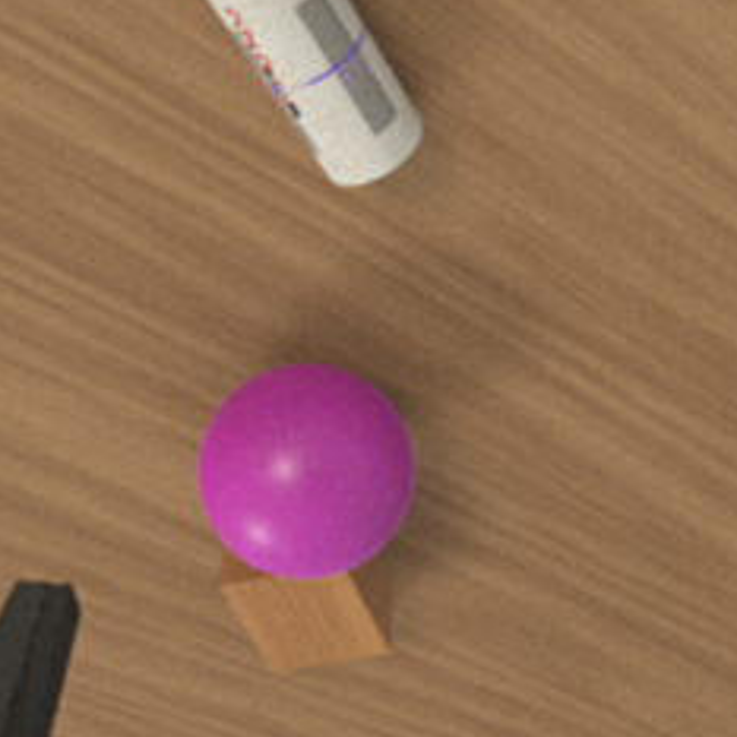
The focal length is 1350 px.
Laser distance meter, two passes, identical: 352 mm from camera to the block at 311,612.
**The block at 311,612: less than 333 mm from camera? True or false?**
False

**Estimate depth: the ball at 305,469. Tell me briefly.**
It's 284 mm away.

